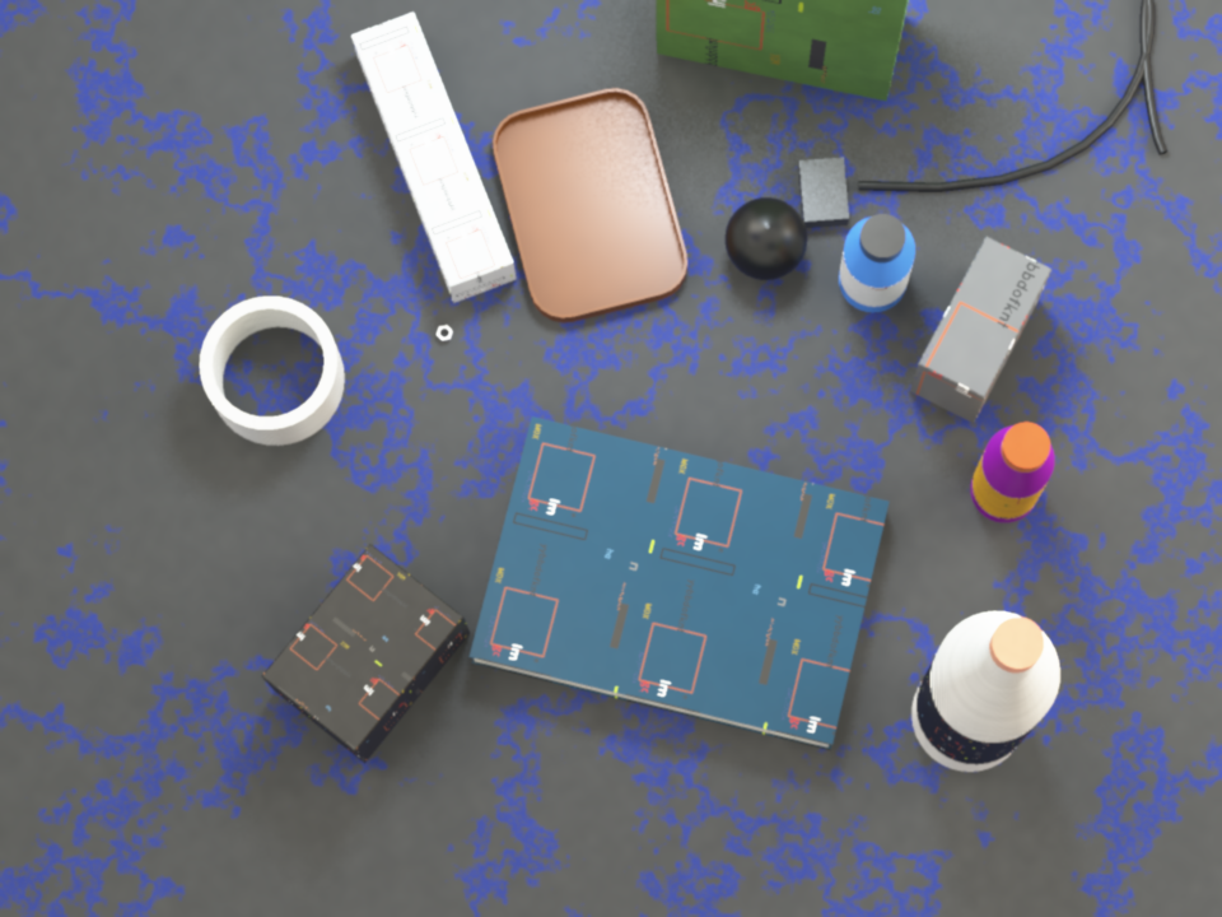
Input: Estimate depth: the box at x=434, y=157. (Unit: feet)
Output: 6.8 ft.
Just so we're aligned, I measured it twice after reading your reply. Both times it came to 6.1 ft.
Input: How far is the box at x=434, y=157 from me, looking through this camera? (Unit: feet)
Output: 6.1 ft.
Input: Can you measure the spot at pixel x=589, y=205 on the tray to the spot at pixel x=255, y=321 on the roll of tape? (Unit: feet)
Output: 0.7 ft.
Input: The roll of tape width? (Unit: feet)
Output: 0.3 ft.
